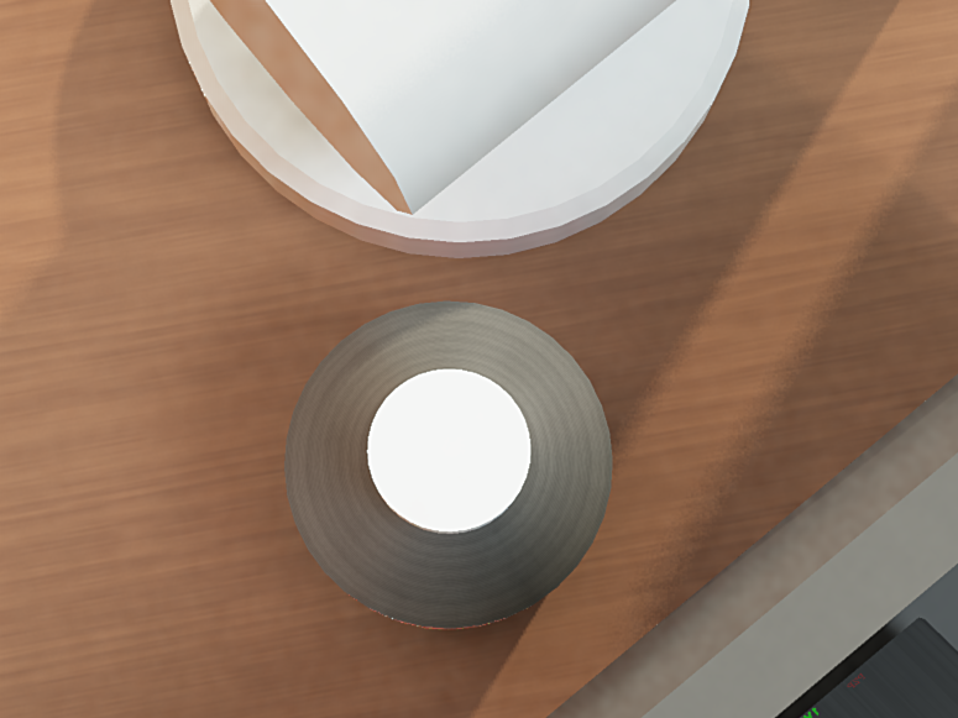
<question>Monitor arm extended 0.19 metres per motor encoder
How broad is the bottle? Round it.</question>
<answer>0.06 metres.</answer>
